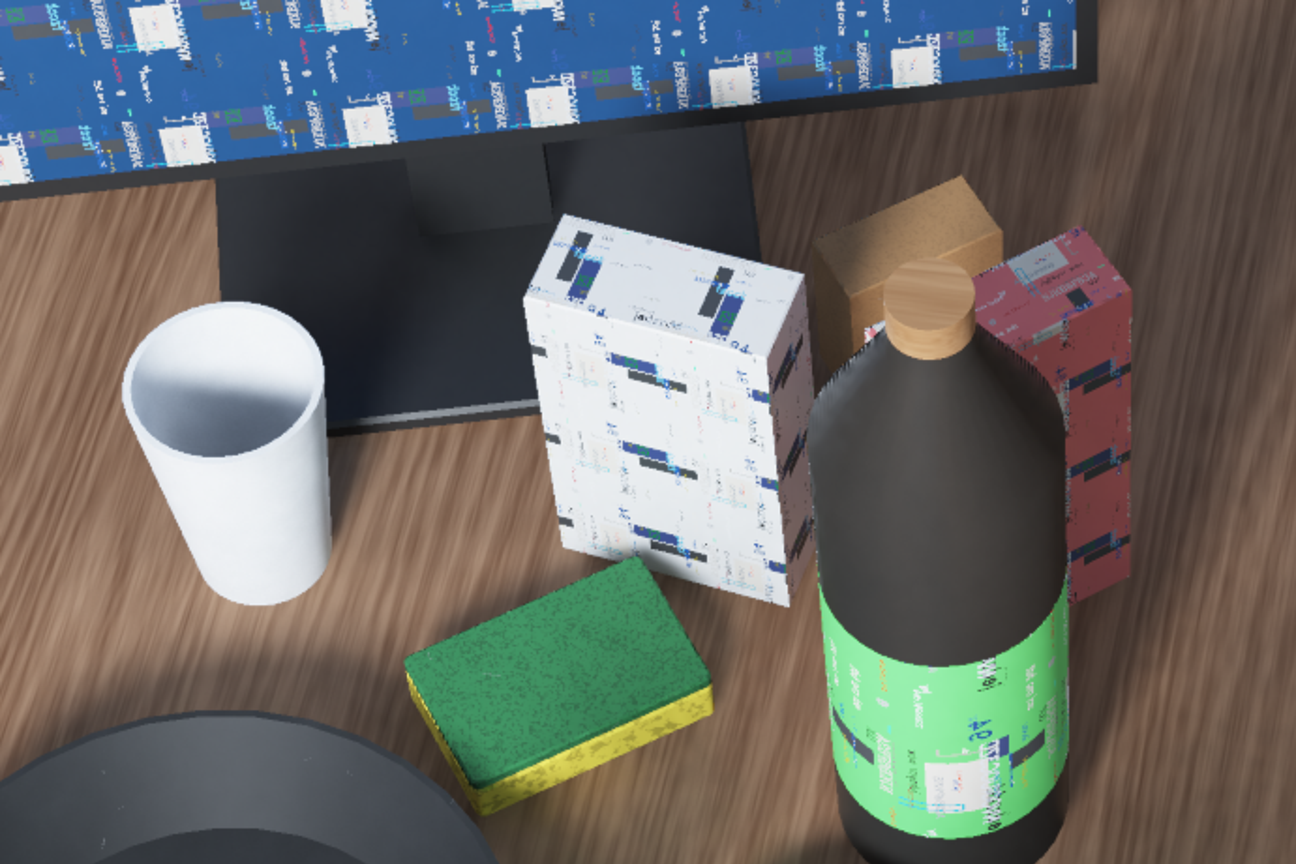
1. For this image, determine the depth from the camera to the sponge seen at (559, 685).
188 centimeters.
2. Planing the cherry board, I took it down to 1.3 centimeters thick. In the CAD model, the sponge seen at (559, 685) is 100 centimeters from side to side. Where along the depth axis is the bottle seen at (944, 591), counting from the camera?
169 centimeters.
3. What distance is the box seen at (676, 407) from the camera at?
184 centimeters.
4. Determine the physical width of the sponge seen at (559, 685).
About 7 centimeters, going by the photo. Is 100 centimeters a typo?
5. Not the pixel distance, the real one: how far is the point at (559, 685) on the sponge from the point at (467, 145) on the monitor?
23 centimeters.
